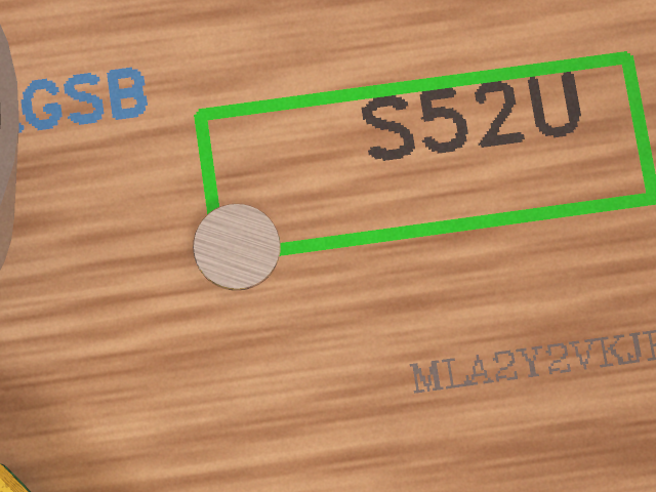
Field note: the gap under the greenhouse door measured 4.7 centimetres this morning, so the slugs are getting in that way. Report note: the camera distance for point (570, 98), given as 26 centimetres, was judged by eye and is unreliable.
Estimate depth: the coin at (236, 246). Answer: Roughly 35.7 centimetres
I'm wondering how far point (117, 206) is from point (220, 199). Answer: Roughly 2.2 centimetres
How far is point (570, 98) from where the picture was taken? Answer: Roughly 36.8 centimetres
